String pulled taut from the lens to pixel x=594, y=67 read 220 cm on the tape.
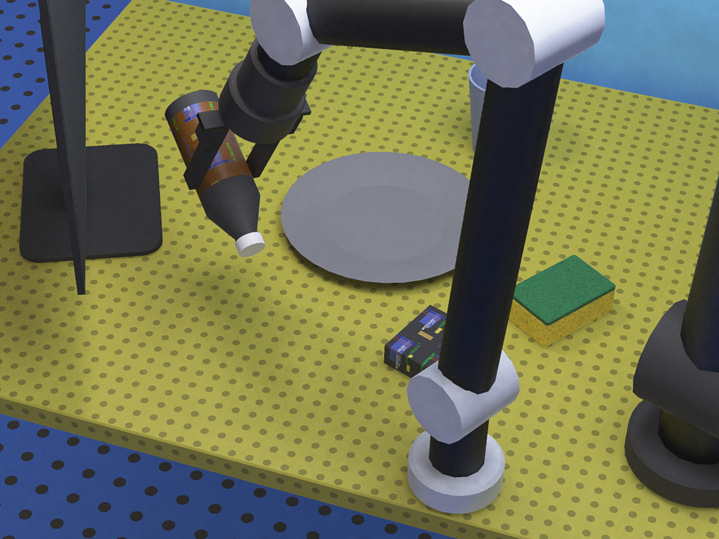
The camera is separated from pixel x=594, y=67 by 220 cm.
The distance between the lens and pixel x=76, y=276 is 161 cm.
